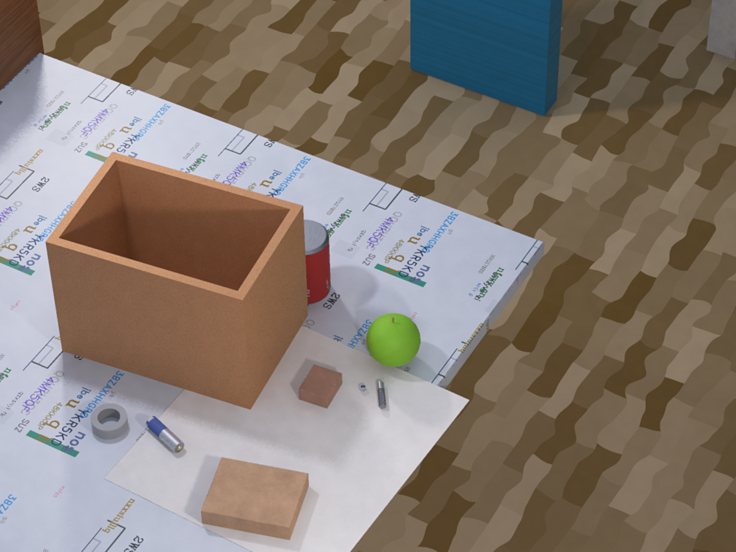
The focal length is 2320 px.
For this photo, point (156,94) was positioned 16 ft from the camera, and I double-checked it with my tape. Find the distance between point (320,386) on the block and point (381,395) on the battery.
roughly 0.3 ft
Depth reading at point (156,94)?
16 ft
